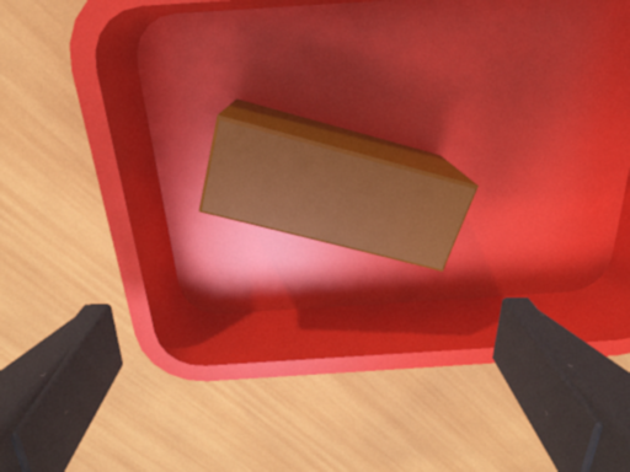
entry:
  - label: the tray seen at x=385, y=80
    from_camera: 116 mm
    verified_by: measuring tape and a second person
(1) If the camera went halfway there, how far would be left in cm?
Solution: That would be 5.8 cm.
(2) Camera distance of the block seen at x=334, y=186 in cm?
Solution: Depth: 9.5 cm.
